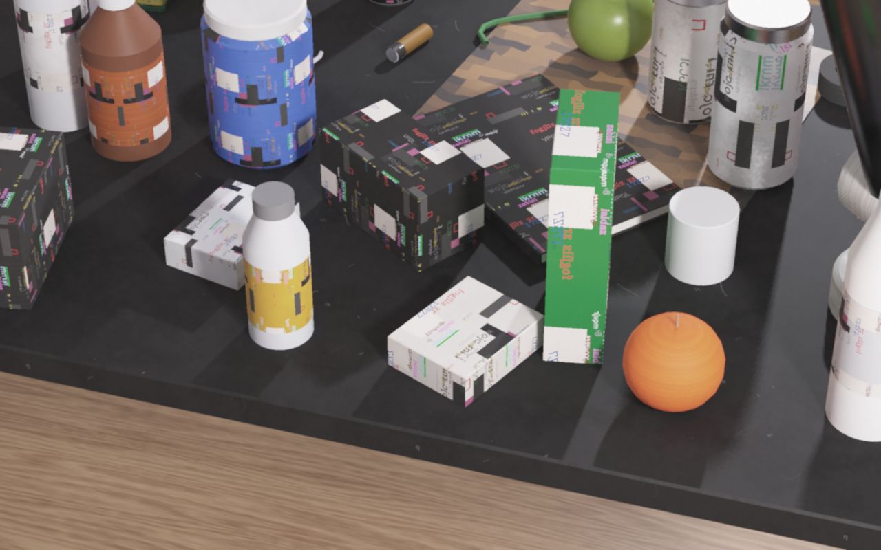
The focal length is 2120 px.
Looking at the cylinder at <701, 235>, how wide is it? For the cylinder at <701, 235>, the width is 0.05 metres.
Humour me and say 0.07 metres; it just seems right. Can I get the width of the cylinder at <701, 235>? The cylinder at <701, 235> measures 0.05 metres across.
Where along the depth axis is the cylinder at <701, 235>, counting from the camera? The camera sees the cylinder at <701, 235> at a depth of 1.58 metres.
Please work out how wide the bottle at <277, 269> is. The bottle at <277, 269> measures 0.05 metres across.
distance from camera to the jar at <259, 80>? Seen from the camera, the jar at <259, 80> lies at a depth of 1.67 metres.
